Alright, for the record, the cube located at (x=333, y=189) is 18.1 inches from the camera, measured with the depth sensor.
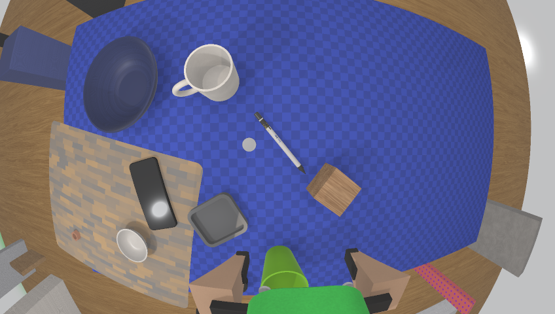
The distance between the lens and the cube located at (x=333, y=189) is 18.1 inches.
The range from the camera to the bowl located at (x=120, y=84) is 18.1 inches.
